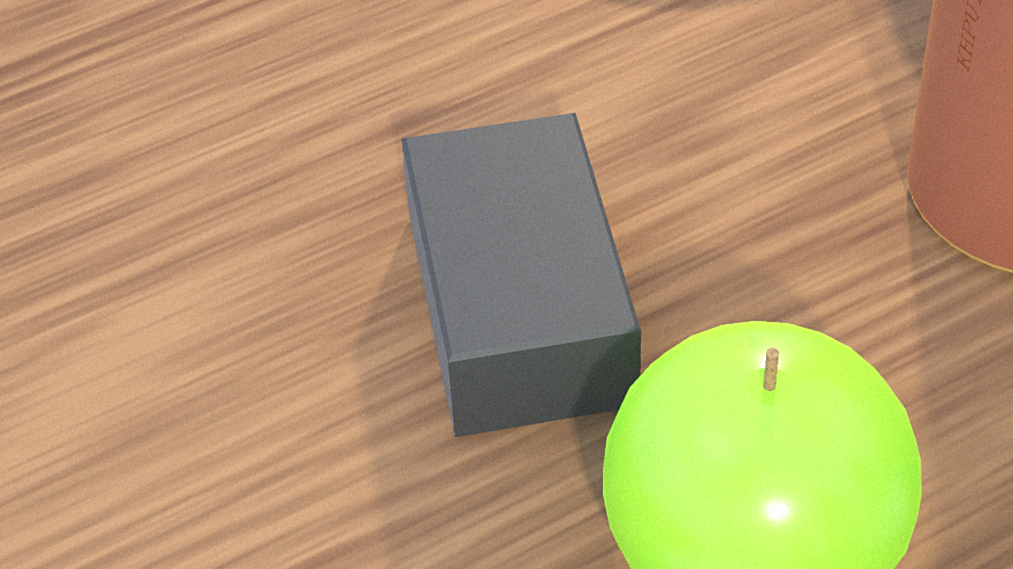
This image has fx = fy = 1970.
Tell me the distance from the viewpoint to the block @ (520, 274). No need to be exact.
45 centimeters.
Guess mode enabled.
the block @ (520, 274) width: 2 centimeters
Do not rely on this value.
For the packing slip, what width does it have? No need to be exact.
4 centimeters.
